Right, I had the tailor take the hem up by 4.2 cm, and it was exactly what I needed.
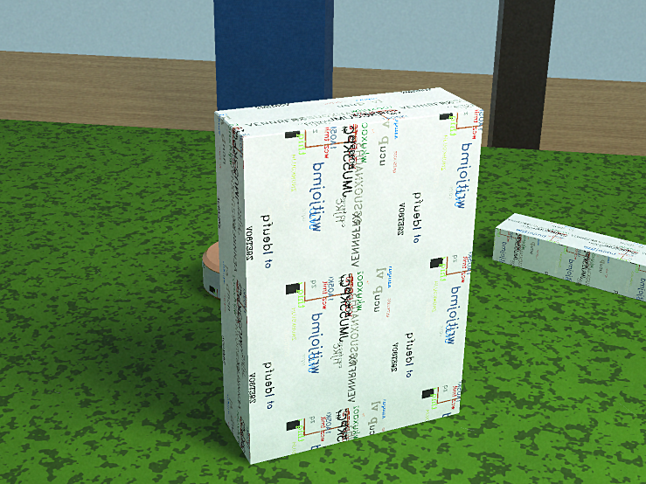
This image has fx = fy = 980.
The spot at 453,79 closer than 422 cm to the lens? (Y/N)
N
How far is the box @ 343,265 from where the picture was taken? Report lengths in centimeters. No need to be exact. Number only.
65
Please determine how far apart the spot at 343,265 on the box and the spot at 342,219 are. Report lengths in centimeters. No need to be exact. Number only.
3
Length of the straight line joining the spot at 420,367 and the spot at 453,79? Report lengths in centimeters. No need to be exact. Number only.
467
